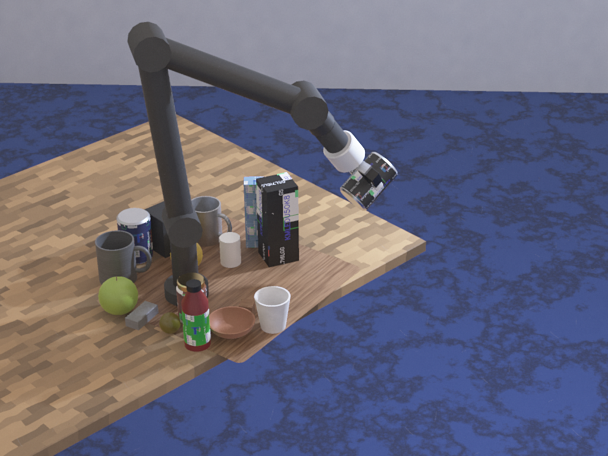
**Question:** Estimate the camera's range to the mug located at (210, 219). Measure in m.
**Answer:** 2.9 m

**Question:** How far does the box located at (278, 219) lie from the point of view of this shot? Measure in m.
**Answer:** 2.8 m

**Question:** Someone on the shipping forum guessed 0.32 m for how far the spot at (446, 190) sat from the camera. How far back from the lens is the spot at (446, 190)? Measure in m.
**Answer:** 5.01 m

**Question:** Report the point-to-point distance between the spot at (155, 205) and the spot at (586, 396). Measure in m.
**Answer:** 1.67 m

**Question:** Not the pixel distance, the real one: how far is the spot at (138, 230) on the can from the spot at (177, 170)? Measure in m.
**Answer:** 0.3 m

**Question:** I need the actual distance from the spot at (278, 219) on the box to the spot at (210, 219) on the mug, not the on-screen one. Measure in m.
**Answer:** 0.19 m

